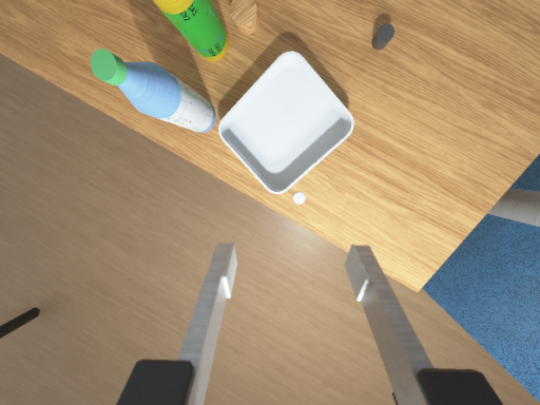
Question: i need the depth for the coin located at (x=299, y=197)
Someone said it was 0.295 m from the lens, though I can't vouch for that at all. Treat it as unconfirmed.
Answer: 0.412 m

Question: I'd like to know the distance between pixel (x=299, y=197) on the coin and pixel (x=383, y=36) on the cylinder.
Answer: 0.309 m

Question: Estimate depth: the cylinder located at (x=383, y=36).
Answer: 0.323 m

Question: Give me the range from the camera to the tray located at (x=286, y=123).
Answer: 0.387 m

